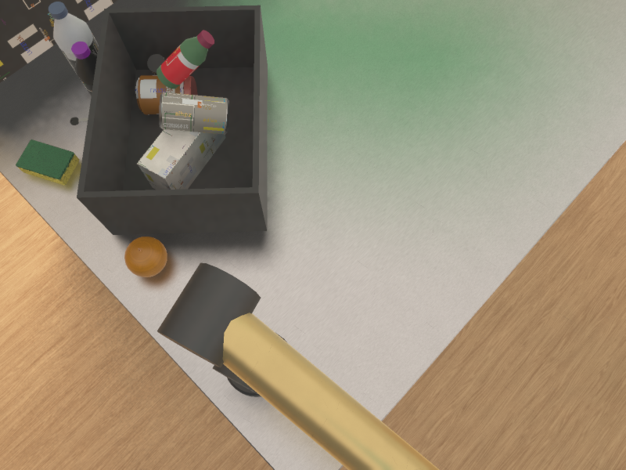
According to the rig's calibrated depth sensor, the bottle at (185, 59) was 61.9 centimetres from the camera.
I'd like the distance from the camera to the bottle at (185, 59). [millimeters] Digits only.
619
